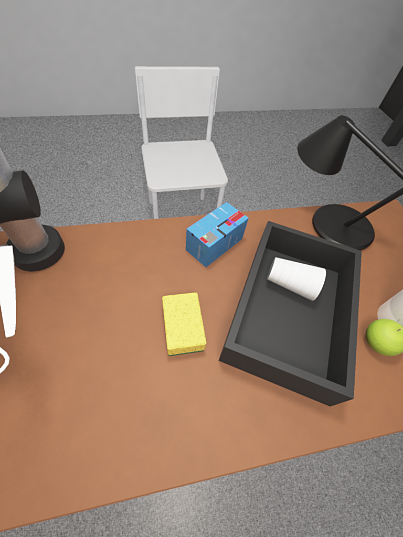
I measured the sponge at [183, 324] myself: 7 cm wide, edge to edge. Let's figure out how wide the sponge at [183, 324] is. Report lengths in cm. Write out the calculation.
Actual size = 7.0 cm (your figure)
There's nothing to calculate: the width is 7.0 cm.
